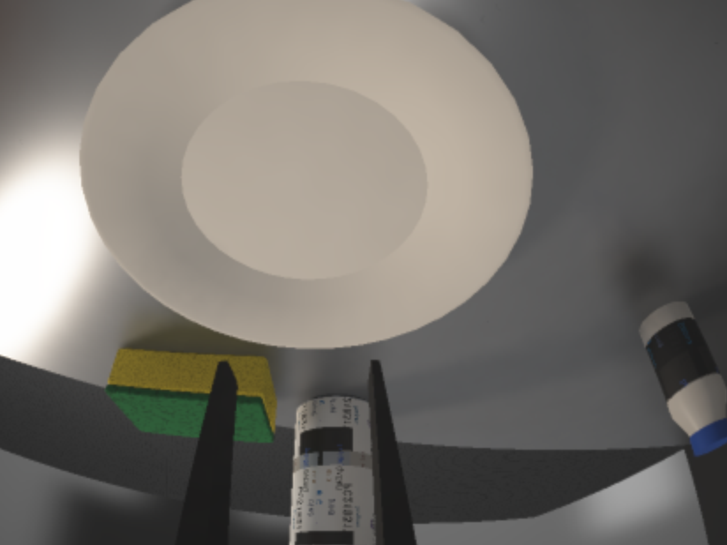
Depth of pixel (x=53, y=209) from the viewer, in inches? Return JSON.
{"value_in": 7.2}
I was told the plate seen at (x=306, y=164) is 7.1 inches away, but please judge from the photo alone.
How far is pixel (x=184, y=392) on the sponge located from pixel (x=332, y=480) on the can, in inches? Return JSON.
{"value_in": 4.6}
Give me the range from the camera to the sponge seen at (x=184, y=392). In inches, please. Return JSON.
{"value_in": 10.2}
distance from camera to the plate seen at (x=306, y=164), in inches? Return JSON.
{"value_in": 6.8}
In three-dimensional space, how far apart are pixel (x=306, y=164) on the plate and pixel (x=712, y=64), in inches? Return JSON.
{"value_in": 7.4}
